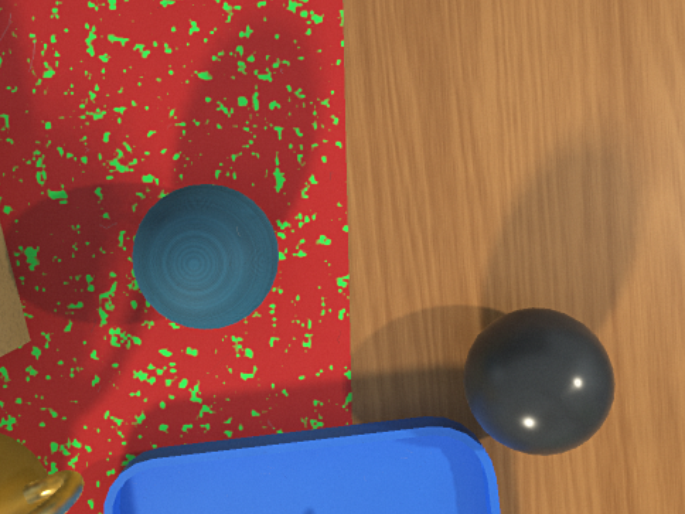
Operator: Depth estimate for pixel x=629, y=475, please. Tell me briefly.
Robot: 408 millimeters, roughly.
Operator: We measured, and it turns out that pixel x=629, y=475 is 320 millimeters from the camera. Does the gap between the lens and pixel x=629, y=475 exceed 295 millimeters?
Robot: Yep.
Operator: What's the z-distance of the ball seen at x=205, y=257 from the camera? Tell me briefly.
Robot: That's 257 millimeters.
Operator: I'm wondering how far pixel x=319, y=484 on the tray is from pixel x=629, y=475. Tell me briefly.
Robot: I get 123 millimeters.
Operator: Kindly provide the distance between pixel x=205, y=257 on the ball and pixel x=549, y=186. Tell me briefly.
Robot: I get 138 millimeters.
